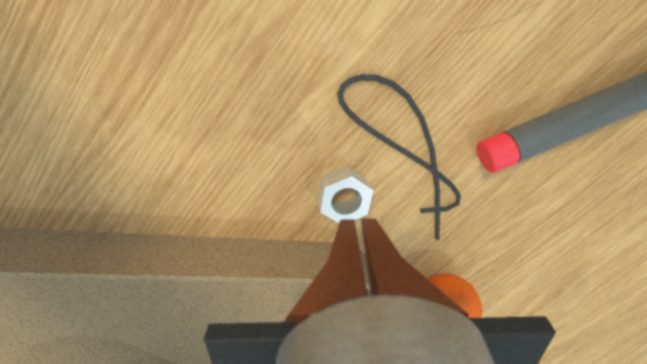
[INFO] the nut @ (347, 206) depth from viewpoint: 186 mm
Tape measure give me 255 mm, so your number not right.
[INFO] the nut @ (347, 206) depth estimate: 255 mm
